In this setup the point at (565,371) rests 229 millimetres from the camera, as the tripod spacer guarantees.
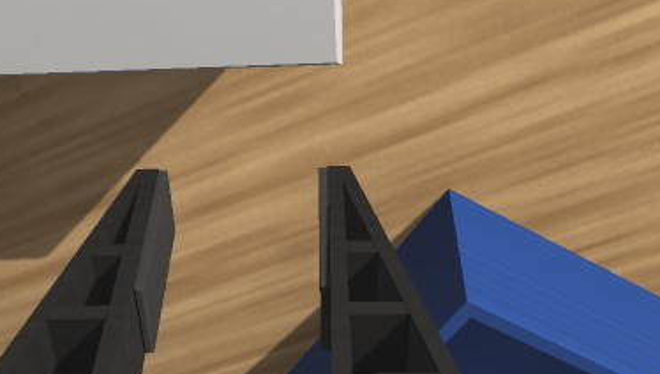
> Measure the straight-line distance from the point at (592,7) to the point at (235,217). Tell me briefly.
The distance from the point at (592,7) to the point at (235,217) is 85 millimetres.
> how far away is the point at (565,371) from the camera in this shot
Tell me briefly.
The distance from the camera to the point at (565,371) is 229 millimetres.
